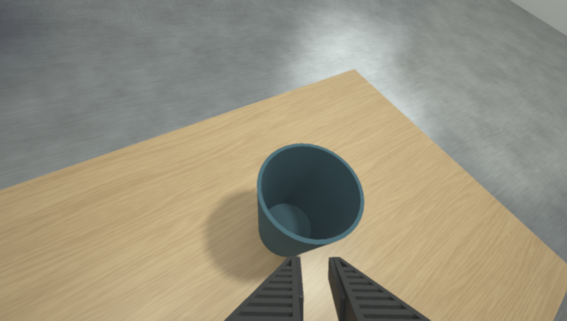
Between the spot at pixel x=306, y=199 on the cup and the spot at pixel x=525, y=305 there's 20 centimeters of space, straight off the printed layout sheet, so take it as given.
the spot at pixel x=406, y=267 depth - 20.3 centimeters
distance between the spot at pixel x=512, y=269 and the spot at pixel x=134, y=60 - 41.7 centimeters
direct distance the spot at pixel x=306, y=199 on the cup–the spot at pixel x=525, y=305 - 20 centimeters
